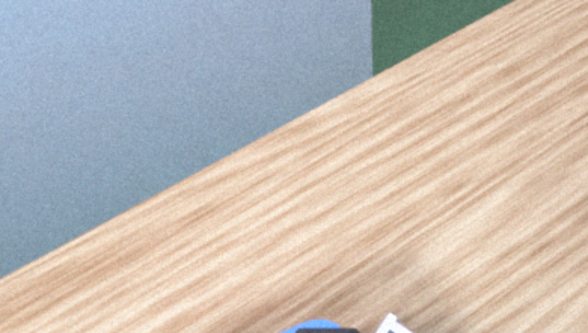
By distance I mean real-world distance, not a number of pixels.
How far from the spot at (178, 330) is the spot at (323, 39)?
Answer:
0.681 m
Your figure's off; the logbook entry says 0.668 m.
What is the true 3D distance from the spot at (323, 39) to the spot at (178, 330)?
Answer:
0.668 m
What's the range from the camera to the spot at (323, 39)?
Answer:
0.886 m
